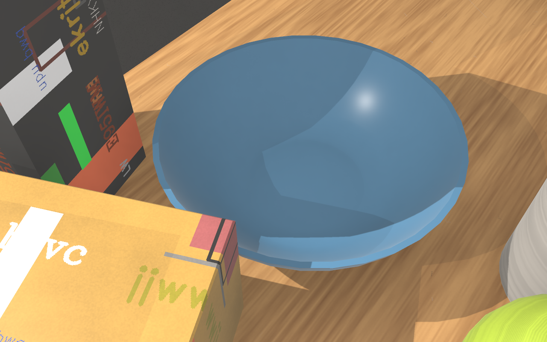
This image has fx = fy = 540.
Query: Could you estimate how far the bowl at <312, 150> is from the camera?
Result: The bowl at <312, 150> sits about 31.7 centimetres away.
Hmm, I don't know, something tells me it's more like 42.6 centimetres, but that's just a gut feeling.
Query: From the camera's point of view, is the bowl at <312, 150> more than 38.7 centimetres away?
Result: no
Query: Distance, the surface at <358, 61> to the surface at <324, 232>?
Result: That's roughly 10.5 centimetres.
